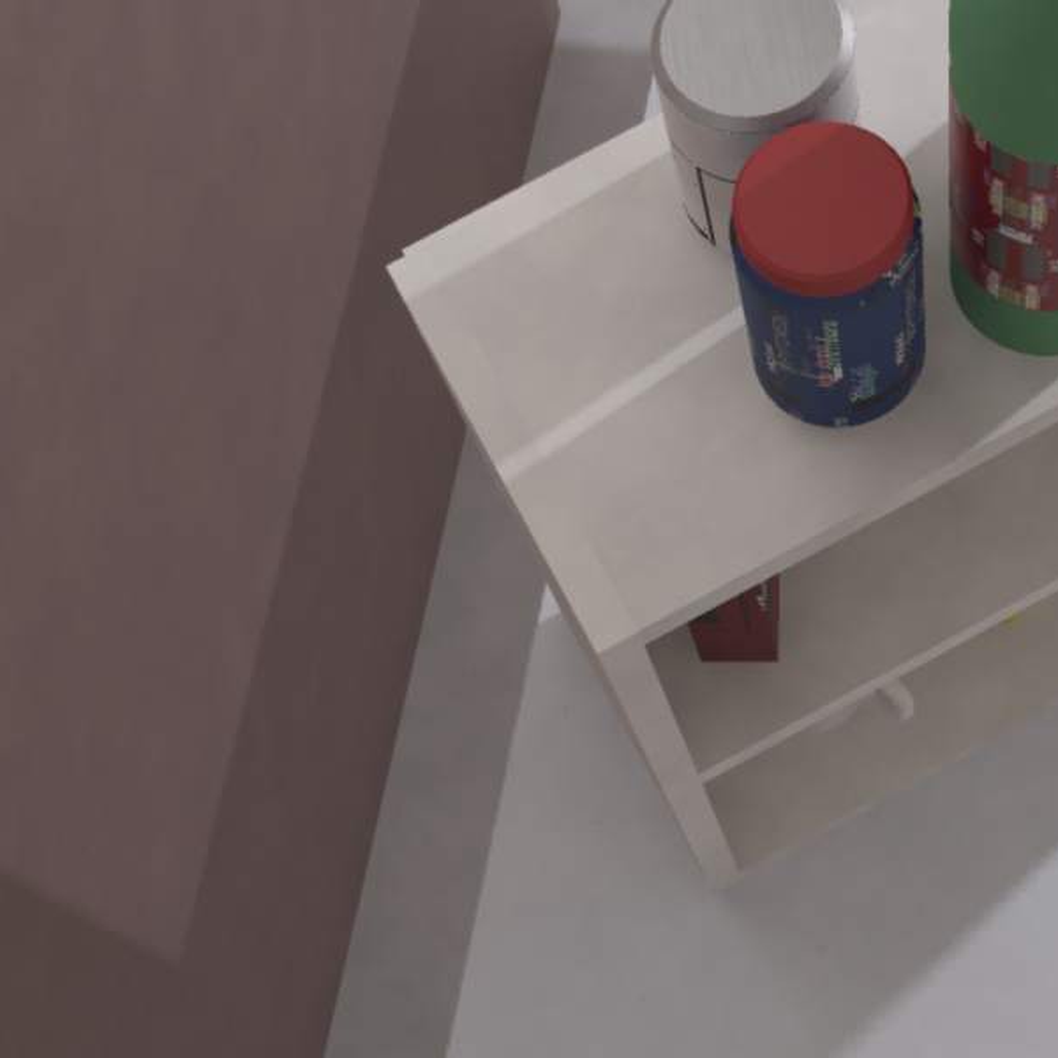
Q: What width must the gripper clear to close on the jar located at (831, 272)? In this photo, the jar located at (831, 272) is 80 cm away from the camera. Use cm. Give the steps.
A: Depth = 80.0 cm (given)
Opposite edges: (738, 279), (923, 270)
Size in the image = sqrt((923 - 738)**2 + (279 - 270)**2) = 185 px
Focal length ~ 2300 px
Physical size = depth * size in the image / focal length = 80.0 * 185 / 2300 = 6.4 cm
